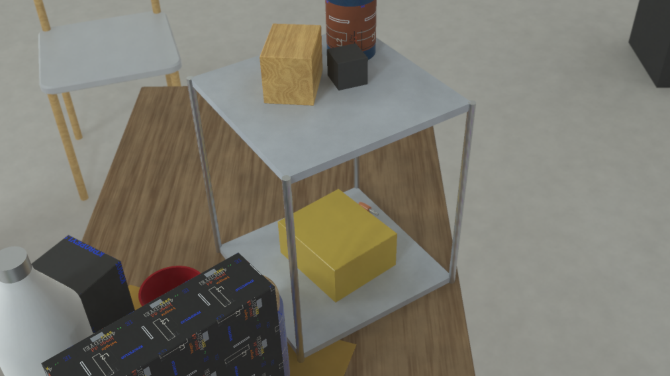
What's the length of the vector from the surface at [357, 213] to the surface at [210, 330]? Roughly 17.5 in
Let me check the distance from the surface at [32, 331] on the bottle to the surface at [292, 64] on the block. Roughly 14.9 in
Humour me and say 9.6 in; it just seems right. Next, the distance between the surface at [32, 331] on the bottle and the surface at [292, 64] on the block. Roughly 14.9 in
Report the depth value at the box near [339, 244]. Roughly 38.8 in
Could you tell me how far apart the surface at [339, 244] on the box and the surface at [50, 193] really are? Roughly 74.1 in
